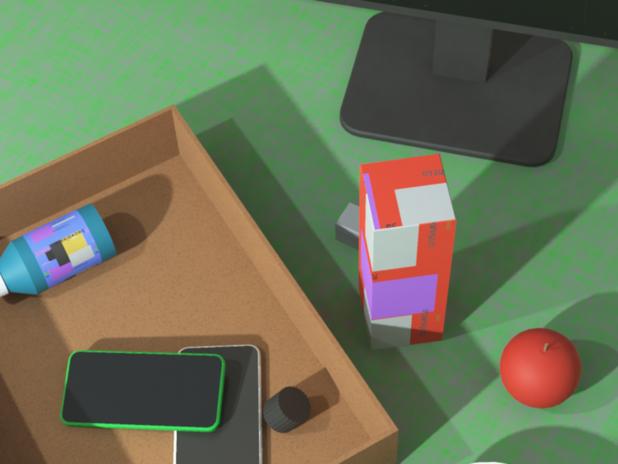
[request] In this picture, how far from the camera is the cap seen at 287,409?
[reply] about 110.3 centimetres
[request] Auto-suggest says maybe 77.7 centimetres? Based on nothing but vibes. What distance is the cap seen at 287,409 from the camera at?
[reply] about 110.3 centimetres
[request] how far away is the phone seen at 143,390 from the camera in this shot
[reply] about 113.4 centimetres
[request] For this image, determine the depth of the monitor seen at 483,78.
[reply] about 132.8 centimetres
